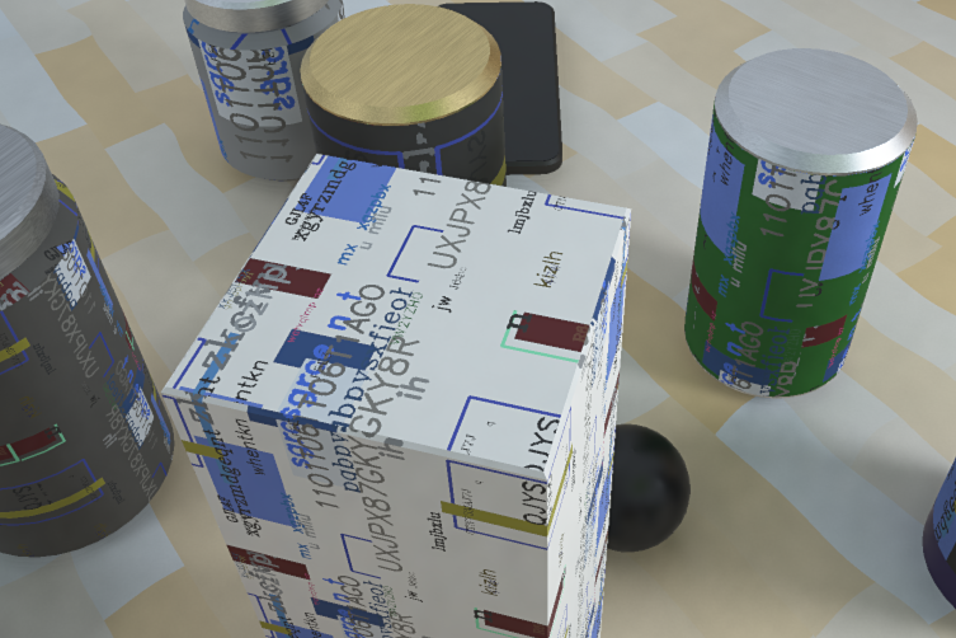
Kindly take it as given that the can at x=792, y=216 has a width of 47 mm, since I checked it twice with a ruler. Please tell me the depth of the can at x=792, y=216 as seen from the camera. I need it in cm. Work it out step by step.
Real size ≈ 4.7 cm (from the question)
Edges: (703, 195), (878, 250)
Size in the image = √((878 - 703)² + (250 - 195)²) = 183 px
Focal length ≈ 1060 px
Depth = focal length · real size / size in the image = 1060 · 4.7 / 183 = 27.2 cm
